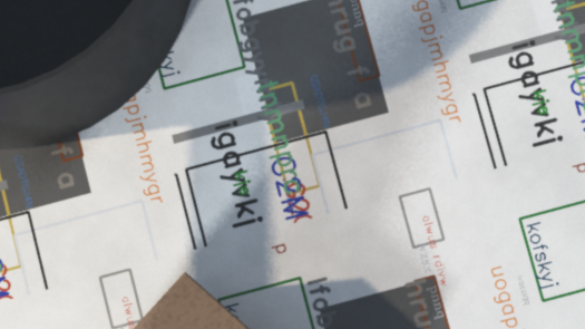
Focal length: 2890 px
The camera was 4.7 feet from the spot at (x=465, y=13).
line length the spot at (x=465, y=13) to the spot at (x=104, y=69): 0.6 feet
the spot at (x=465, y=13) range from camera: 4.7 feet
